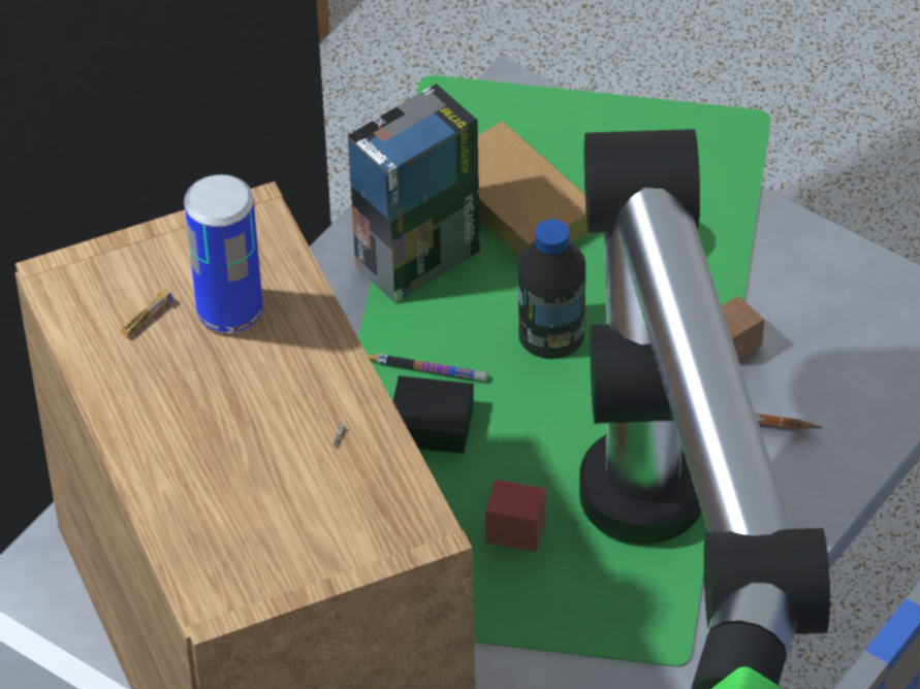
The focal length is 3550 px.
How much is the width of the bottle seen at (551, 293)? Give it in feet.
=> 0.2 feet
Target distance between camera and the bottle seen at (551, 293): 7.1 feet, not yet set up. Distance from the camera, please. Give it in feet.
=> 10.4 feet
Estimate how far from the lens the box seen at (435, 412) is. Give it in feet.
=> 10.3 feet
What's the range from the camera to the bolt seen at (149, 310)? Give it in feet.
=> 9.2 feet
